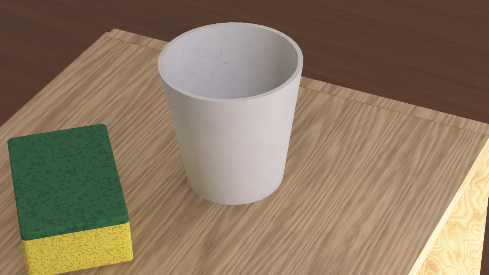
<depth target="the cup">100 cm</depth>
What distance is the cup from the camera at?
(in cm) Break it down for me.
Depth: about 100.0 cm (as stated)
No estimate is needed, so the answer is 100.0 cm.
